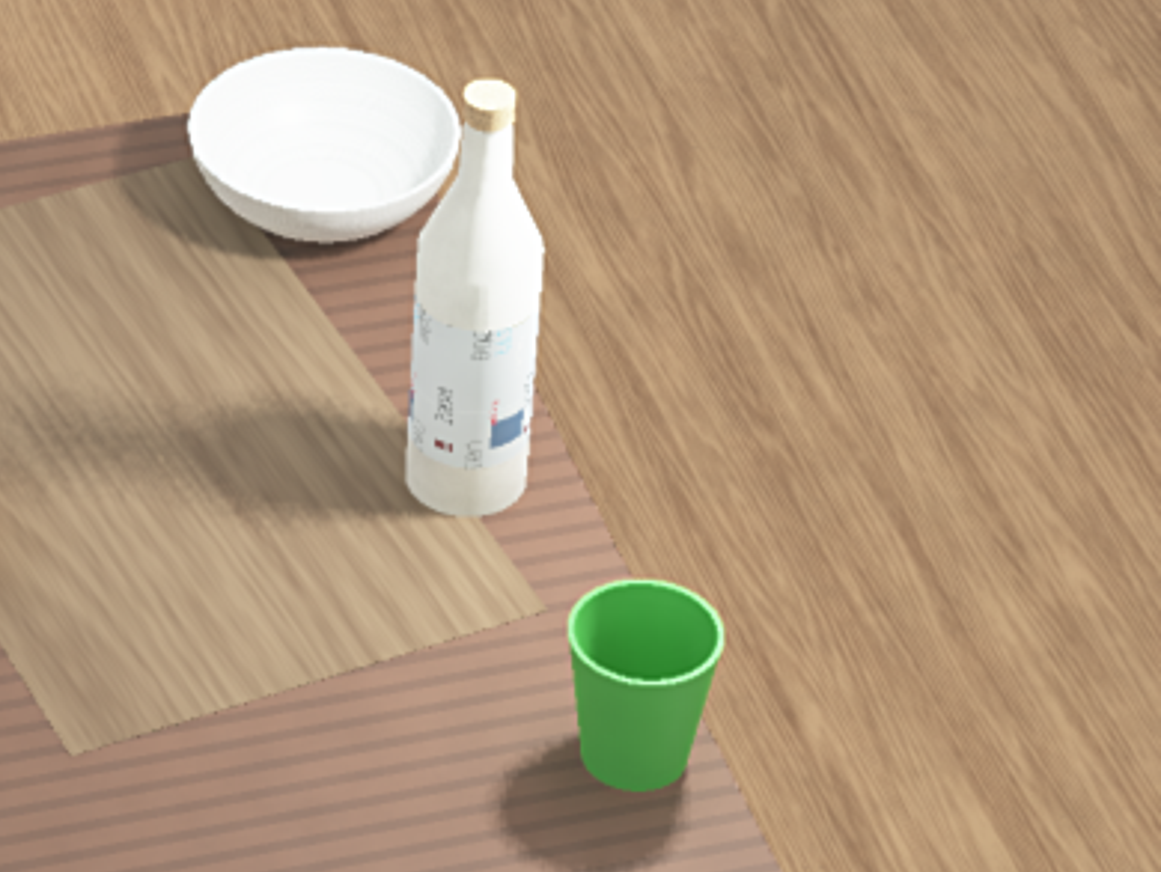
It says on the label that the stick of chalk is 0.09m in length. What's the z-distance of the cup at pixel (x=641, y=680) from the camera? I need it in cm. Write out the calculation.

Physical size ≈ 12.3 cm
Edges: (645, 581), (645, 790)
Size in the image = 790 − 581 = 209 px
Focal length ≈ 5250 px
Depth = focal length × physical size ÷ size in the image = 5250 × 12.3 ÷ 209 = 309.0 cm
